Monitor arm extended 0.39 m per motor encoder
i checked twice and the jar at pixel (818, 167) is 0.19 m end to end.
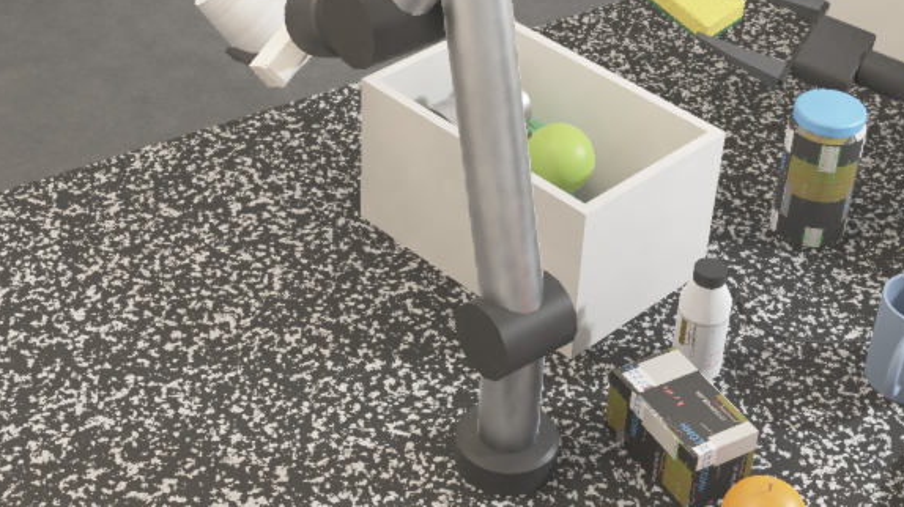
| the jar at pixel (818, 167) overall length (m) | 0.19 |
